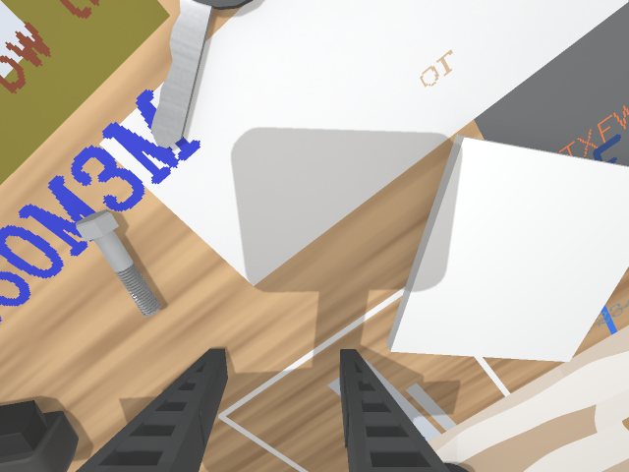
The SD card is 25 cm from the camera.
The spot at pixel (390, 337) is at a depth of 11.3 cm.
